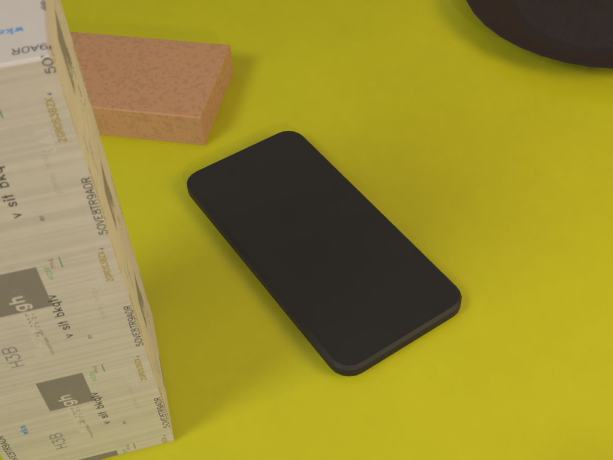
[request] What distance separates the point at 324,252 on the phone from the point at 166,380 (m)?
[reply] 0.099 metres
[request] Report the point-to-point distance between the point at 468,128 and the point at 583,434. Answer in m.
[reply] 0.197 metres
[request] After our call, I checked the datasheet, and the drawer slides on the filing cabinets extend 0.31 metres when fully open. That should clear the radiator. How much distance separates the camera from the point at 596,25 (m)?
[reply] 0.536 metres
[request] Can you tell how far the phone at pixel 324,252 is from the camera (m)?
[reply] 0.409 metres
